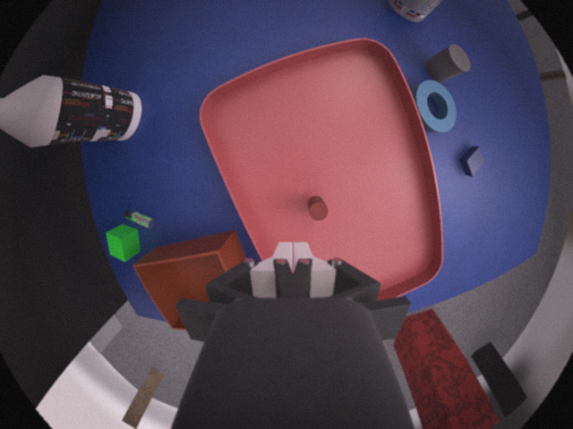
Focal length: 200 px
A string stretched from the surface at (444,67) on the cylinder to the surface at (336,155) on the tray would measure 170 millimeters.
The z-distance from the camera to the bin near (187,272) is 243 millimeters.
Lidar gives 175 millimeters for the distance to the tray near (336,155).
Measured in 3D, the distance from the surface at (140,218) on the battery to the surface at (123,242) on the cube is 41 millimeters.
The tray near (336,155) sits 175 millimeters from the camera.
